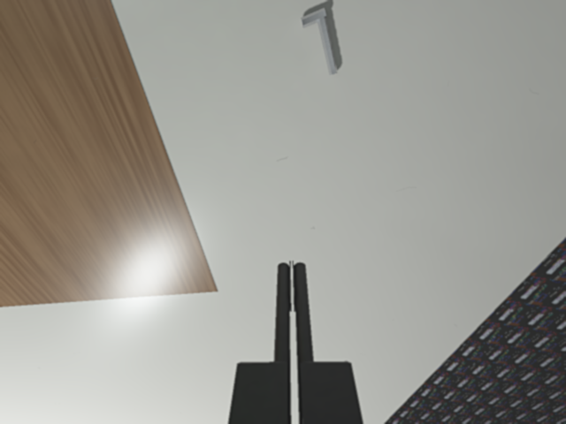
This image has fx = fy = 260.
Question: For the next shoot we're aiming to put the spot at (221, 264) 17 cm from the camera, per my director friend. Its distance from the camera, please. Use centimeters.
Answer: Approximately 30.8 cm

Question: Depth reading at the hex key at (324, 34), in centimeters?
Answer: Approximately 18.3 cm

